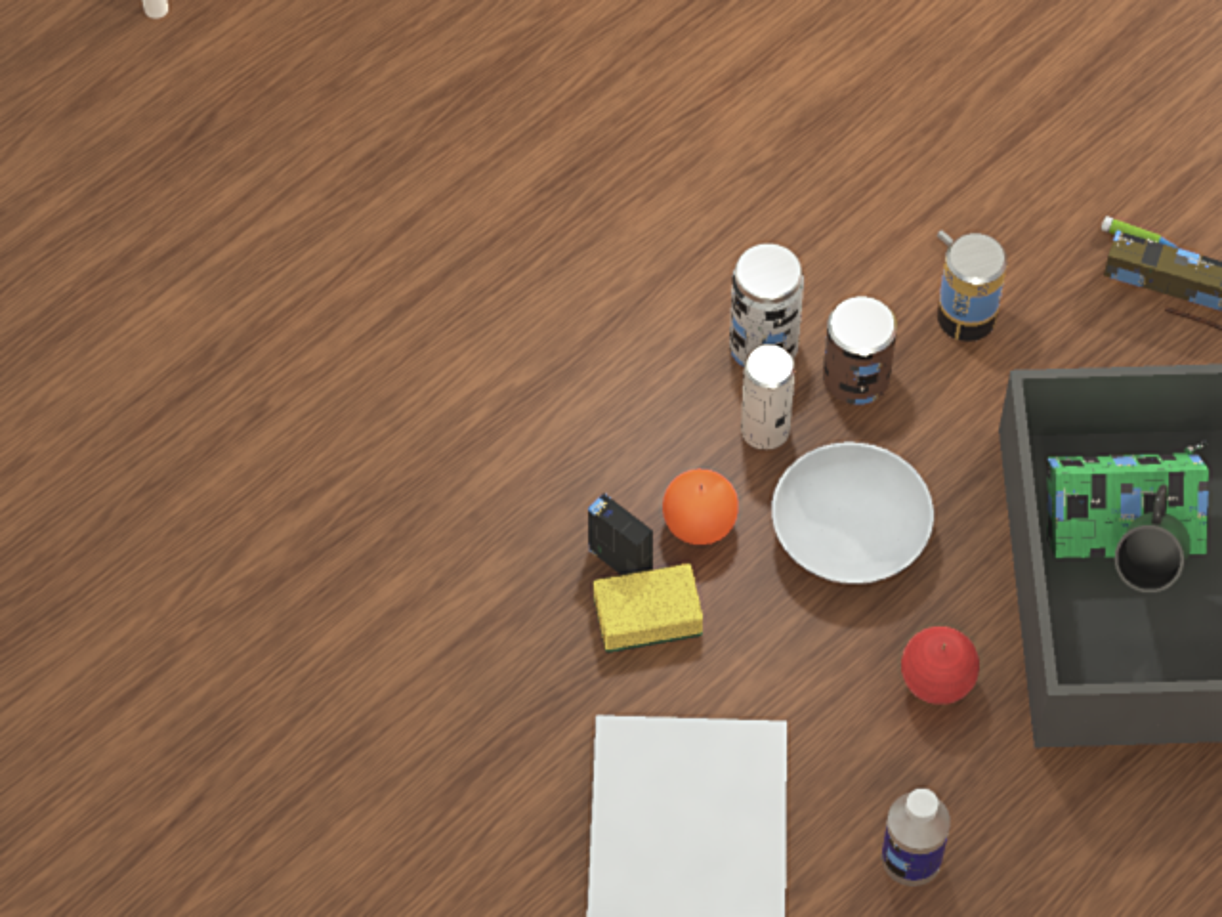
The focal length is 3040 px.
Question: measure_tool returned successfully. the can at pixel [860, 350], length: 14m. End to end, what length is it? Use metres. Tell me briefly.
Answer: It looks closer to 0.12m, so I'd double-check that 14m.

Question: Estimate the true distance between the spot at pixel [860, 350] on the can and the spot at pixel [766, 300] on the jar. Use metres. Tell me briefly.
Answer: Looks like 0.11m.

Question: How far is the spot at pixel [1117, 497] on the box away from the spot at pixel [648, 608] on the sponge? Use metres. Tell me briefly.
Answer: My estimate is 0.5m.

